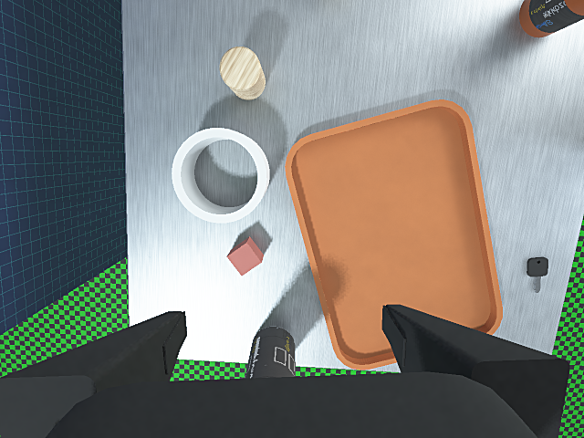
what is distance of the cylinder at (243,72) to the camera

It's 12.1 inches away.

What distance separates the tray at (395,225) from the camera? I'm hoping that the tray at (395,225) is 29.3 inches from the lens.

Maybe 15.4 inches.

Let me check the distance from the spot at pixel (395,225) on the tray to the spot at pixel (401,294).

It comes to 3.3 inches.

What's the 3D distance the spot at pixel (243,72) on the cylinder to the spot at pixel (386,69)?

Looks like 6.2 inches.

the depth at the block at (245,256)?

Roughly 14.7 inches.

